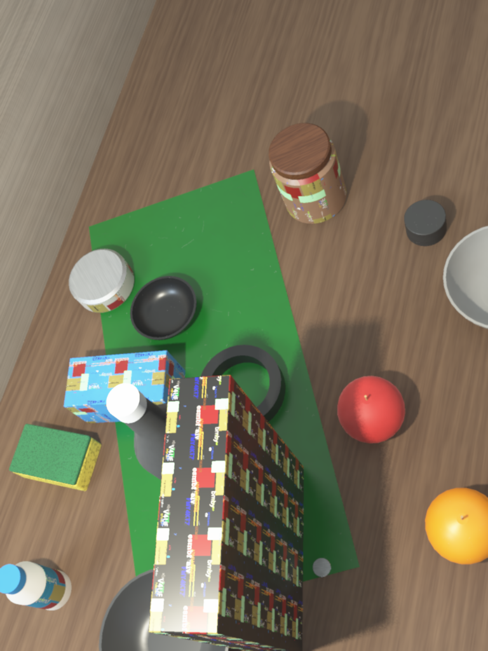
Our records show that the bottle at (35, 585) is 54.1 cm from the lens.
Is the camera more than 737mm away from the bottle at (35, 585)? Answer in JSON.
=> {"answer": false}
